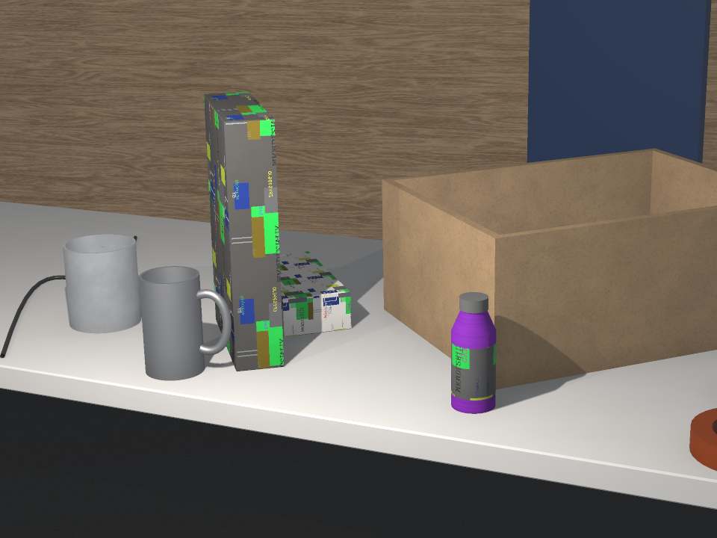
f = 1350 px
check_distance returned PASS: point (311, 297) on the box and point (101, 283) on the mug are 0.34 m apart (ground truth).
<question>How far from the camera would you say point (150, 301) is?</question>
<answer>Along the camera's viewing axis, point (150, 301) is 1.97 m out.</answer>
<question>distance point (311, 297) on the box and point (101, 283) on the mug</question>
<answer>The distance from point (311, 297) on the box to point (101, 283) on the mug is 0.34 m.</answer>
